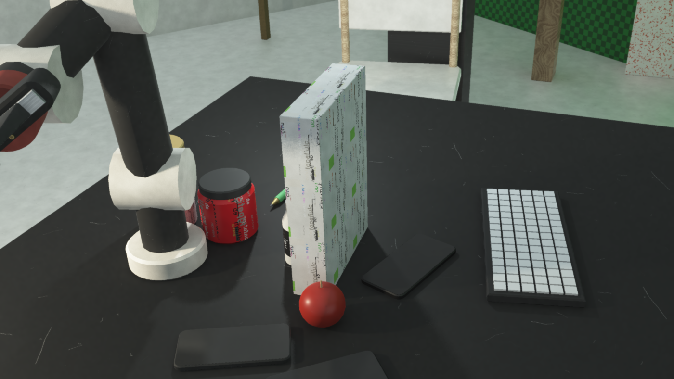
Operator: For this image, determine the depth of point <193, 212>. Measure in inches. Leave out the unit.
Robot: 45.5
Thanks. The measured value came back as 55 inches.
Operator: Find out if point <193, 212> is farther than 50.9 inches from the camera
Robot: Yes.
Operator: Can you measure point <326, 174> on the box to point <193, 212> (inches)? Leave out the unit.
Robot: 16.1
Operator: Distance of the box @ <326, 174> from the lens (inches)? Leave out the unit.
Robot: 43.2
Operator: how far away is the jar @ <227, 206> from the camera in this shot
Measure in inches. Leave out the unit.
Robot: 51.3
